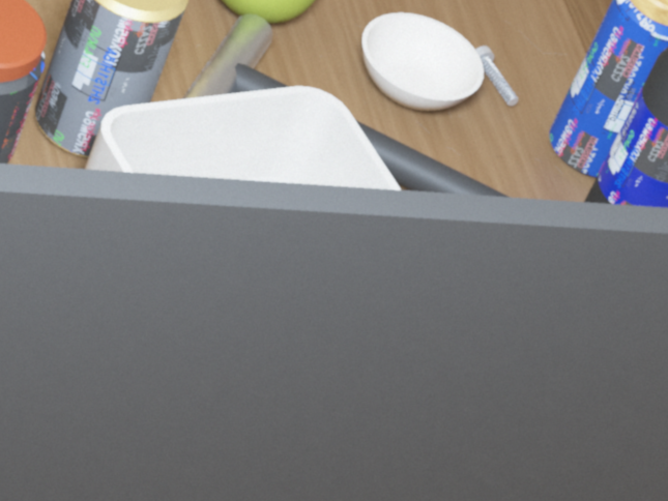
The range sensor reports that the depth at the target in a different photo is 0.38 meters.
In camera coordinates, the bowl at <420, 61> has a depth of 2.2 meters.
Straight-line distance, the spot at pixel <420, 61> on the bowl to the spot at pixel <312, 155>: 0.2 meters.
